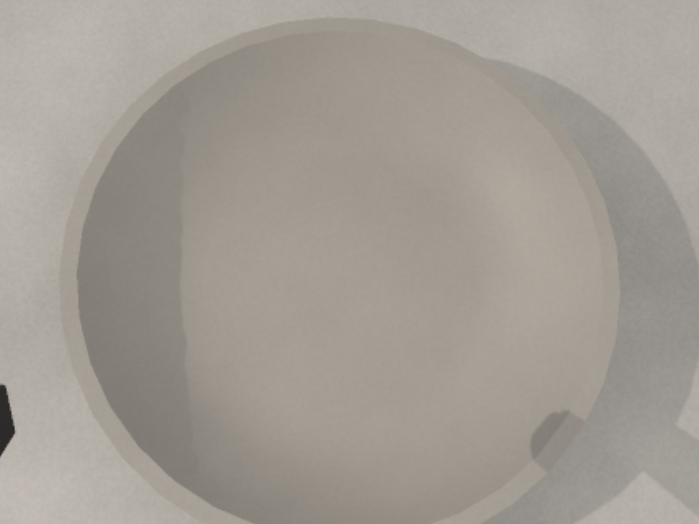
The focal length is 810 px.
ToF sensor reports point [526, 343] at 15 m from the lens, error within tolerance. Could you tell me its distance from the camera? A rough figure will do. I think there's been a mix-up: it looks like 15 cm, not 15 m.
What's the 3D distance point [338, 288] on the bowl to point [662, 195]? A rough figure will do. Roughly 7 cm.
